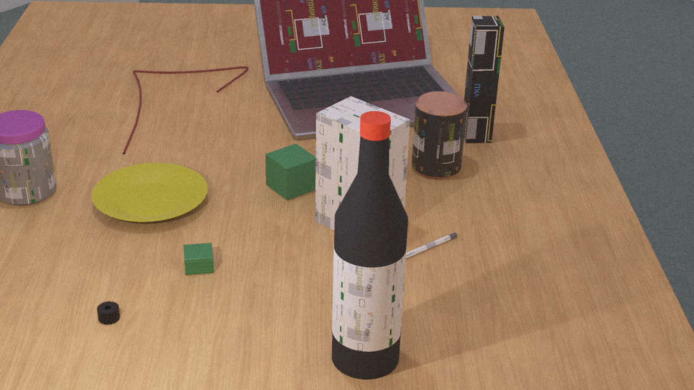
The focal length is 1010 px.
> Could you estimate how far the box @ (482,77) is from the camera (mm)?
~1518 mm
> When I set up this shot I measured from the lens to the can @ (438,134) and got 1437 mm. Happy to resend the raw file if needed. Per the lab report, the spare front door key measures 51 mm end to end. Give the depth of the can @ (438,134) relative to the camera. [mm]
1437 mm
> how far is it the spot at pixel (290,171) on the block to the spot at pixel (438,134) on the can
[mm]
~218 mm
